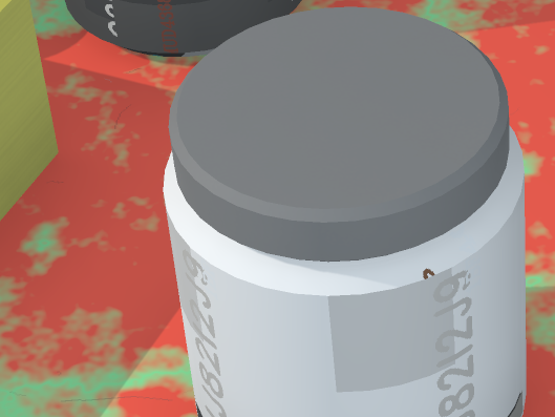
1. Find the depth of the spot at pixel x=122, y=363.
Approximately 560 mm
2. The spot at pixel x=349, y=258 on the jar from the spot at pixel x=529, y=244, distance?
Approximately 135 mm
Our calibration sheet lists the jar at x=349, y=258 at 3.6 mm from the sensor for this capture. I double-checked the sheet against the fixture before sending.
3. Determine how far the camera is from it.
That 3.6 mm doesn't fit this picture. I'd estimate 457 mm.
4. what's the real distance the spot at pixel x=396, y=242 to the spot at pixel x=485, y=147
Approximately 29 mm
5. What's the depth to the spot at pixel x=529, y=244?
Approximately 581 mm
